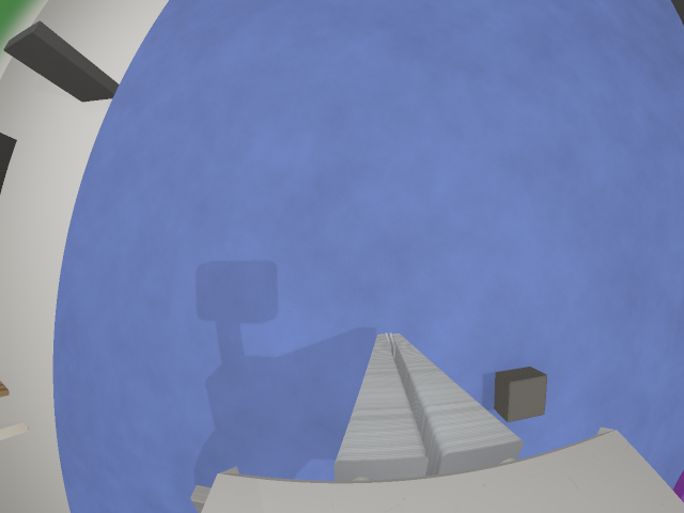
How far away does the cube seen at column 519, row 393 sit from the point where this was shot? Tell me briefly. Looks like 15 centimeters.
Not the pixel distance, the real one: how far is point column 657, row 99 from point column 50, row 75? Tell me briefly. approx 218.8 centimeters
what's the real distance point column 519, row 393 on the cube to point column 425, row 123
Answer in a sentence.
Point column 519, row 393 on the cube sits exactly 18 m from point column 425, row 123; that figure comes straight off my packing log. That 18 m doesn't fit this picture. I'd estimate 17.8 centimeters.
